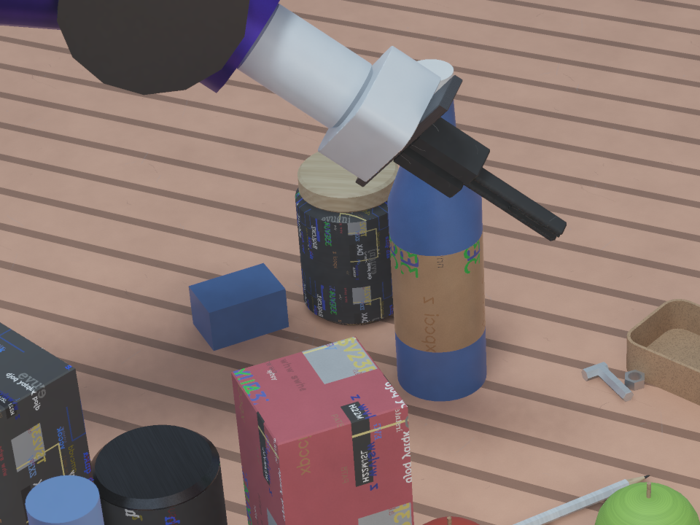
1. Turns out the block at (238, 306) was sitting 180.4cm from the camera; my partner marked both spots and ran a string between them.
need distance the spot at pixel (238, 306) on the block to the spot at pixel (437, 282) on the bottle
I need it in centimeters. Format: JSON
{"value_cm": 21.6}
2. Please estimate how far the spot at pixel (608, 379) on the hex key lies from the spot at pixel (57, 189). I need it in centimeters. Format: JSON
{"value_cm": 62.6}
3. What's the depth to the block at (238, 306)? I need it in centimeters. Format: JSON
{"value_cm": 180.4}
